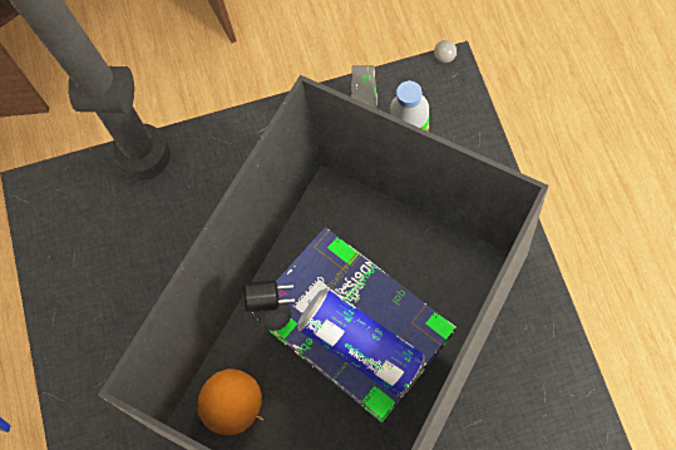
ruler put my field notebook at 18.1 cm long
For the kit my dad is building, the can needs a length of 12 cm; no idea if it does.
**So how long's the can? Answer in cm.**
13.8

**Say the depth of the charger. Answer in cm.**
99.9

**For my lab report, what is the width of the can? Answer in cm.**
5.1

